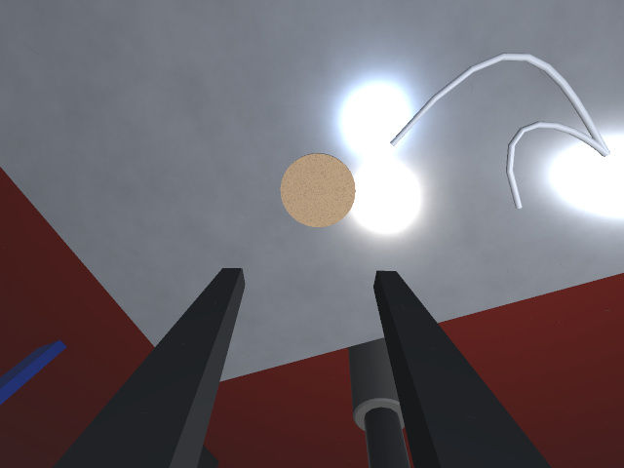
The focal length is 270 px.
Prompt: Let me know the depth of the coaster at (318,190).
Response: 305 mm

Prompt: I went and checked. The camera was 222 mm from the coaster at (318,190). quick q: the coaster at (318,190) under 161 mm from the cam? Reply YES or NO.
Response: NO

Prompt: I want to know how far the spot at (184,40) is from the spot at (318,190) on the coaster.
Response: 141 mm

